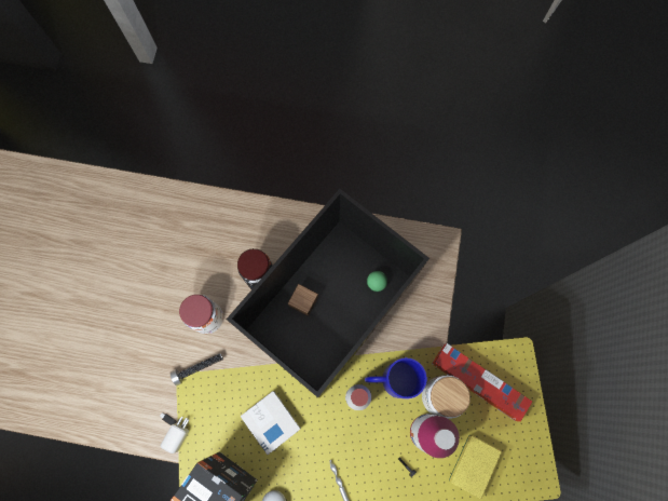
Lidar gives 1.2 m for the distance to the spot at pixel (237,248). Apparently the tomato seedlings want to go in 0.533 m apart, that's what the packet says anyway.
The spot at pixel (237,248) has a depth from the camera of 1.2 m.
